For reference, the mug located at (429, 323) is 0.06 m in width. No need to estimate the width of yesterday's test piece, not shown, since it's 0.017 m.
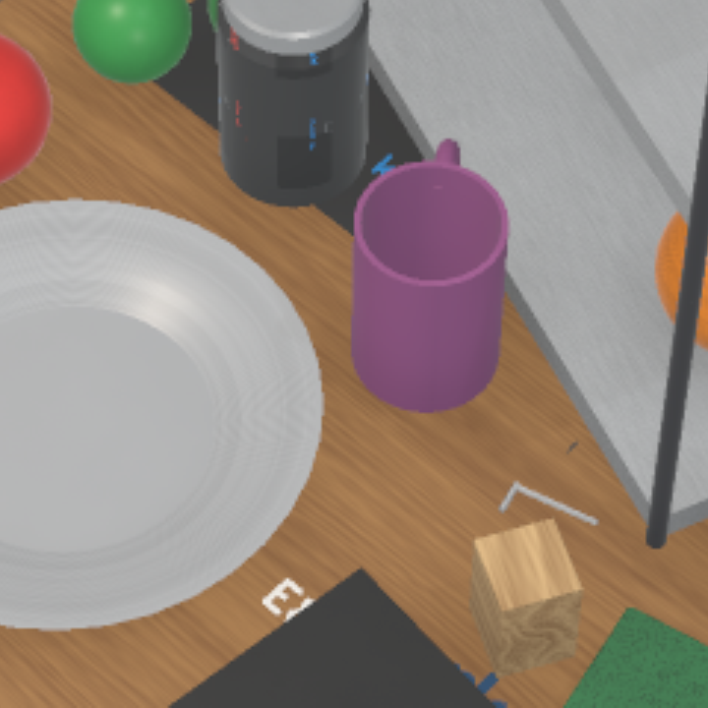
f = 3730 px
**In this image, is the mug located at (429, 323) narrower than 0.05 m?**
nope

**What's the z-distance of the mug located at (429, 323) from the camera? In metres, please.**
1.52

